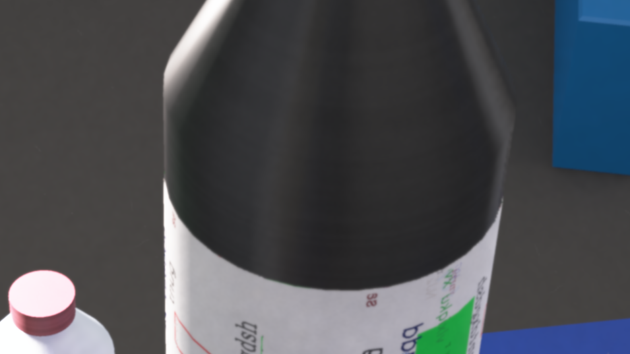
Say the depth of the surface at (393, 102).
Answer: 0.315 m
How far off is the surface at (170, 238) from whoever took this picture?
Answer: 0.356 m
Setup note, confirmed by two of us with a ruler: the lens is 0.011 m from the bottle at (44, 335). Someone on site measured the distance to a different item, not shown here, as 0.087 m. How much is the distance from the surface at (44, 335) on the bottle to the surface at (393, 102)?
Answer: 0.529 m
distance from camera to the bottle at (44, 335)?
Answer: Roughly 0.819 m. The 0.011 m figure must have the wrong number or unit.
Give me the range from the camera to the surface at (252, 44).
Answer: 0.317 m
